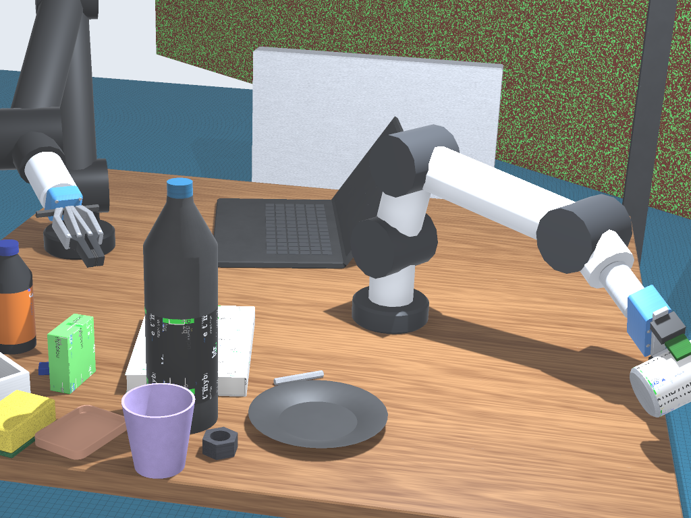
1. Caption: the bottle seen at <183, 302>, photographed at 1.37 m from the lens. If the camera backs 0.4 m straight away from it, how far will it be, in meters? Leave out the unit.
1.77
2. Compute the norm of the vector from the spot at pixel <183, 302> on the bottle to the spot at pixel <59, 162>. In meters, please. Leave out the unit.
0.42
